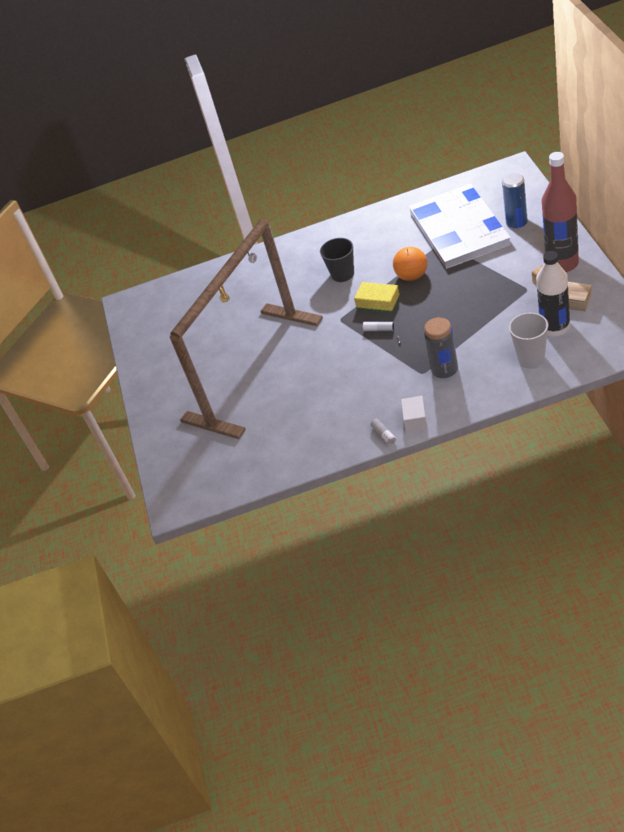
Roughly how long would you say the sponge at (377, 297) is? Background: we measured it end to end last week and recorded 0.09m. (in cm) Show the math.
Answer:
Real span = 9.0 cm (your figure)
No estimate is needed, so the answer is 9.0 cm.
